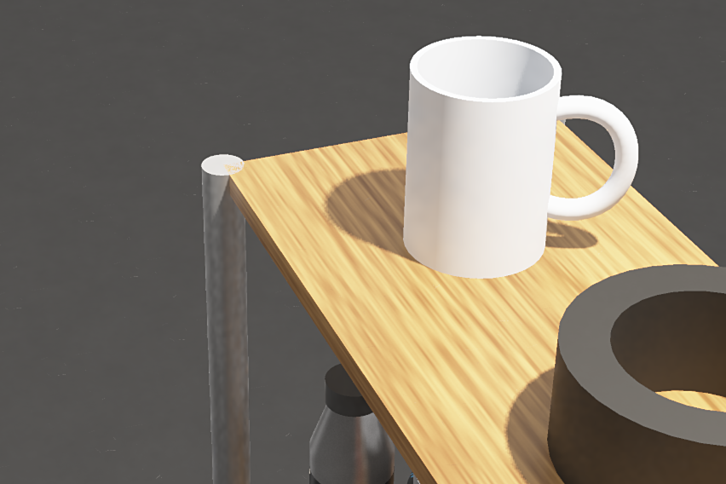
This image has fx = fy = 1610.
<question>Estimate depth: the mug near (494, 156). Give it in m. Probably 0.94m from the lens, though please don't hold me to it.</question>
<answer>0.684m</answer>
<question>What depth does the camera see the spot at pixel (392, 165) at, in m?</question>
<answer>0.803m</answer>
